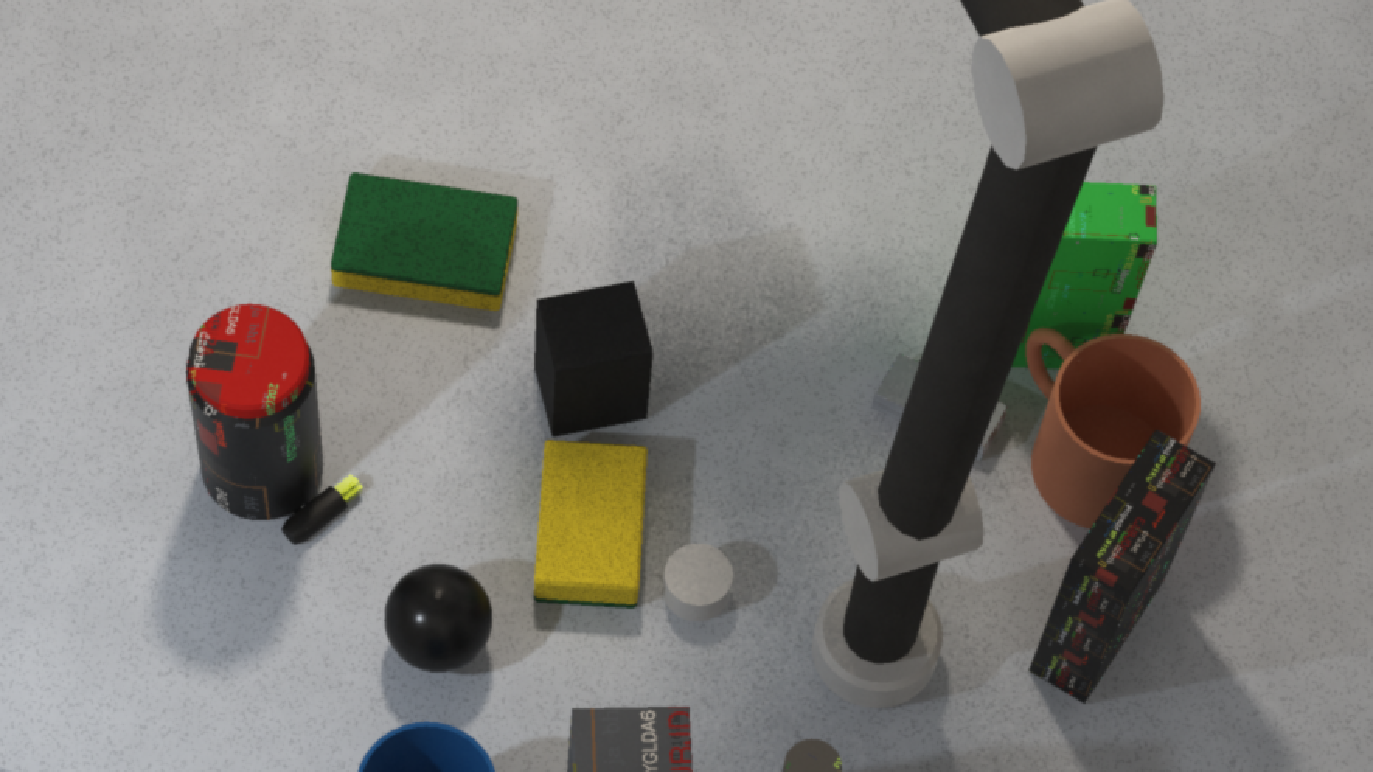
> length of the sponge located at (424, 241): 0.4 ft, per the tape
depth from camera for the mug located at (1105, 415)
8 ft
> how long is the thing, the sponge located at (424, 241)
0.4 ft
